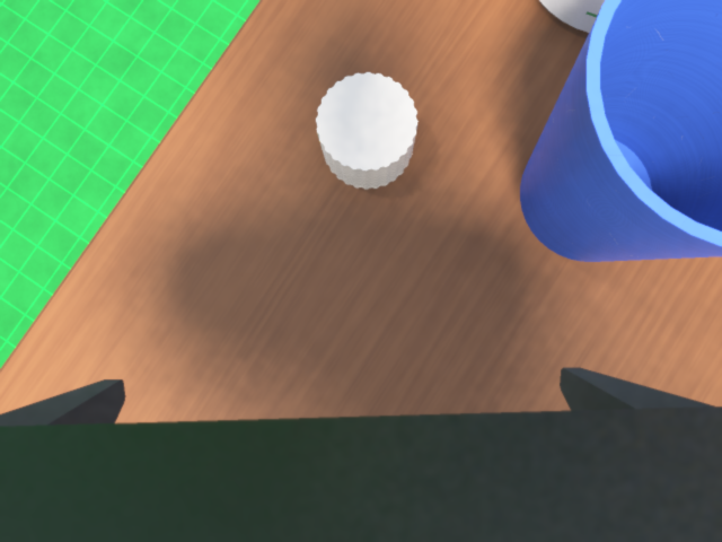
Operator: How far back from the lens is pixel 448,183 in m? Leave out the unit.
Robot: 0.237
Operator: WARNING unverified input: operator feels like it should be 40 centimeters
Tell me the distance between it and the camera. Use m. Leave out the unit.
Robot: 0.237
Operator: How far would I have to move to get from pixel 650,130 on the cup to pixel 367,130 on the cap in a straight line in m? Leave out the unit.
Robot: 0.104
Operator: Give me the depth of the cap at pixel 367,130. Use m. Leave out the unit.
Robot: 0.213
